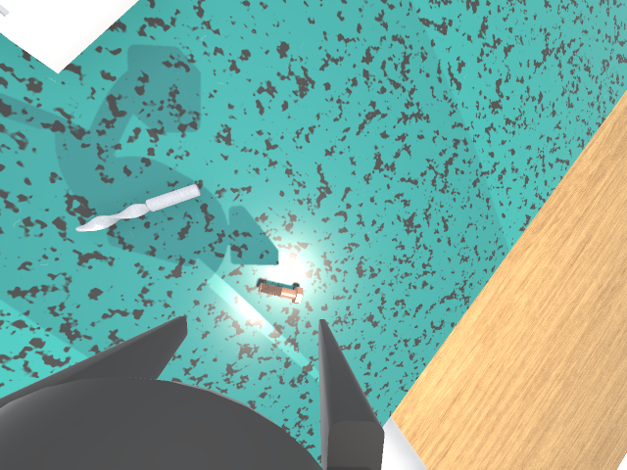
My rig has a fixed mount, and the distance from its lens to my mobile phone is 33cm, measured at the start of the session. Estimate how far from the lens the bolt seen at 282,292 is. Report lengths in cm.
The distance from the camera to the bolt seen at 282,292 is 18.1 centimetres.

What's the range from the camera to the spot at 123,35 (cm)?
The spot at 123,35 sits 13.9 centimetres from the camera.

